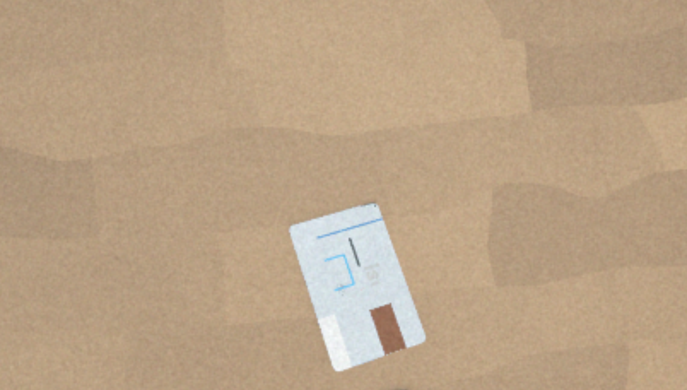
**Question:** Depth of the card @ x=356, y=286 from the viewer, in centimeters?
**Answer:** About 43.4 centimetres

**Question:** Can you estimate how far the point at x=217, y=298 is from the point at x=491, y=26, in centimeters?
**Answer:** About 25.1 centimetres

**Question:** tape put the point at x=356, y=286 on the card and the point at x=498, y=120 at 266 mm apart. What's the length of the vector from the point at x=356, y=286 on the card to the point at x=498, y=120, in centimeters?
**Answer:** 26.6 centimetres

